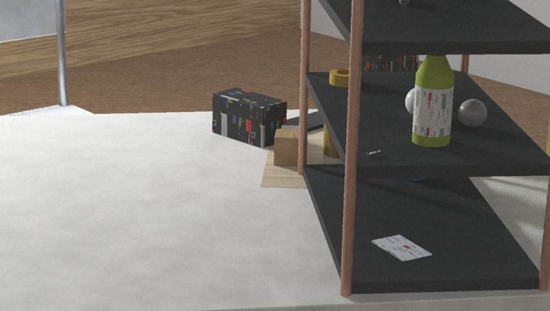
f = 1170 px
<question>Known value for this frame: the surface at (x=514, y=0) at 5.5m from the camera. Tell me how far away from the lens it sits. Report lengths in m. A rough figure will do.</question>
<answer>5.5m</answer>
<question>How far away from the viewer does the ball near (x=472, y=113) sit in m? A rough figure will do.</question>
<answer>1.7m</answer>
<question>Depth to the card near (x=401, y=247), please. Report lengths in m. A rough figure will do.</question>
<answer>1.7m</answer>
